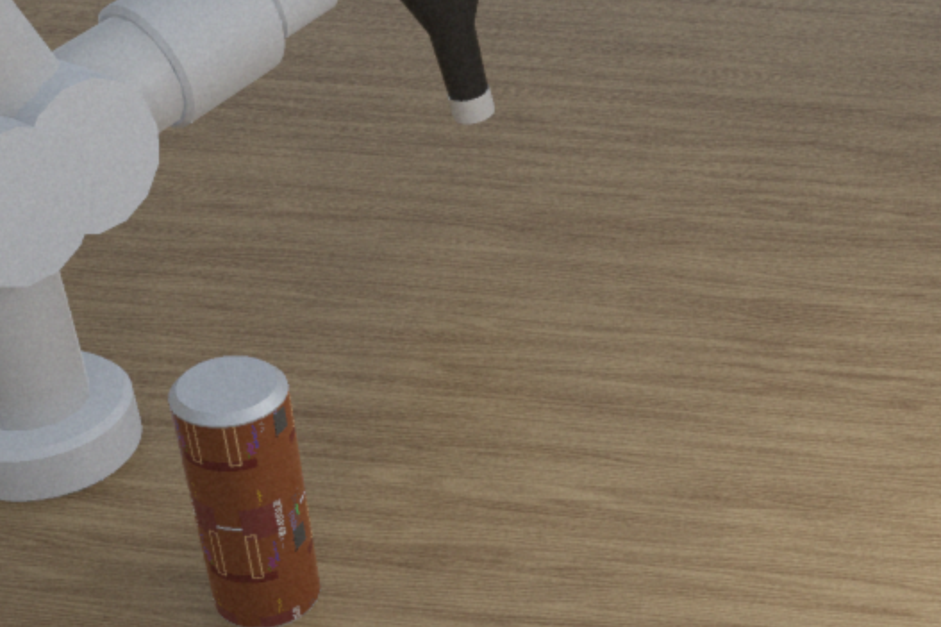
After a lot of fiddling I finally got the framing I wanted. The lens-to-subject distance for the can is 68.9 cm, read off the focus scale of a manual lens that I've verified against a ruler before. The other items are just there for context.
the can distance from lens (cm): 68.9
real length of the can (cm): 14.6
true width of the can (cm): 5.5
